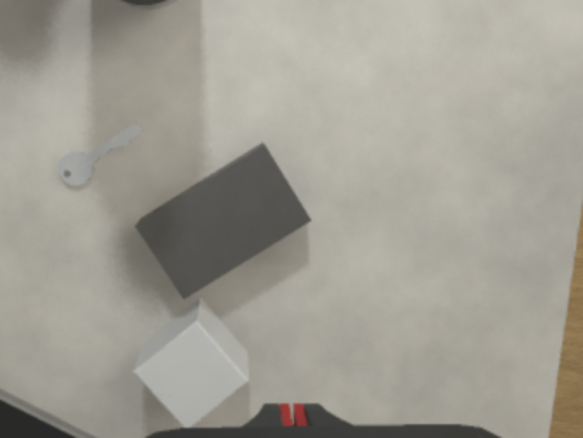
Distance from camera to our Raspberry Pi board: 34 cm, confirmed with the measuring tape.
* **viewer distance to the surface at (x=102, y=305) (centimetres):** 36.5
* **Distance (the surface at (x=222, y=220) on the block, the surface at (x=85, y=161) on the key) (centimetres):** 8.4
